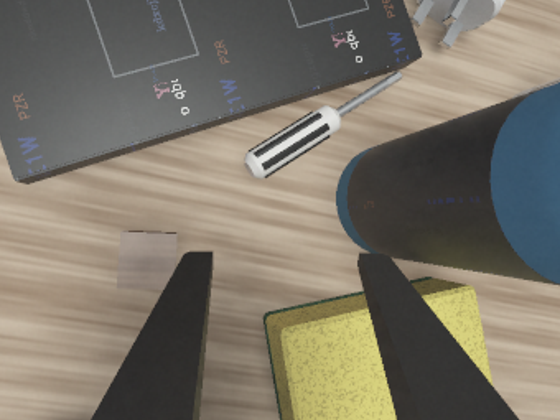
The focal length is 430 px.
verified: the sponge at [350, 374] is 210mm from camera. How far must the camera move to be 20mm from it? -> 190mm
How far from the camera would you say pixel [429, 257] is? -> 193mm
